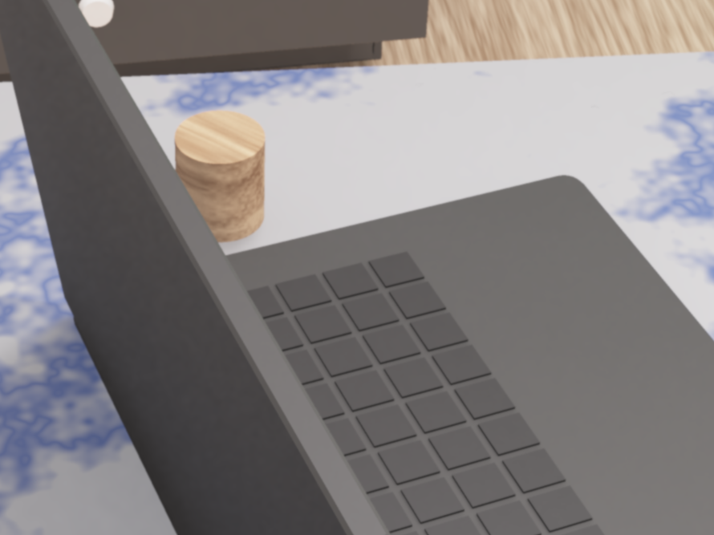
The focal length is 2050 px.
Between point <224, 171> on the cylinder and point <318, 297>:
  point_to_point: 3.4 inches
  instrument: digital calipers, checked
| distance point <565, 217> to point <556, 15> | 68.5 inches |
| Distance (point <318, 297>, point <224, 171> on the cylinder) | 3.4 inches |
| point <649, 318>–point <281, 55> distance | 65.2 inches |
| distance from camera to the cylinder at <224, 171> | 41.9 inches |
